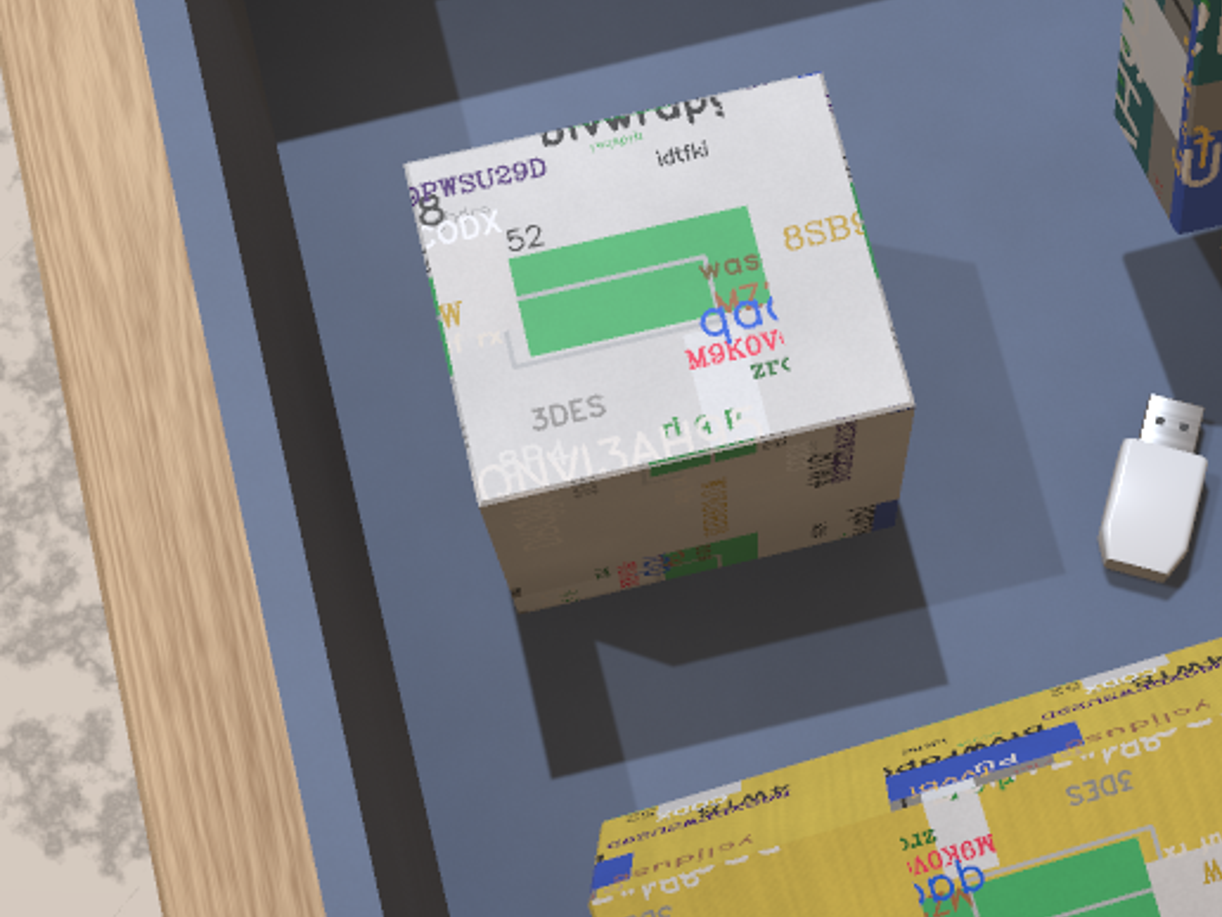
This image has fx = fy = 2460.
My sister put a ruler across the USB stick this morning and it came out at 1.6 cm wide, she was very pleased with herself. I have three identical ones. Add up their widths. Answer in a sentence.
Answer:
Going by the figure you gave, it's 4.8 cm.
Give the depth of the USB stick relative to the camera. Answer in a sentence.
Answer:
The depth is 44.2 cm.
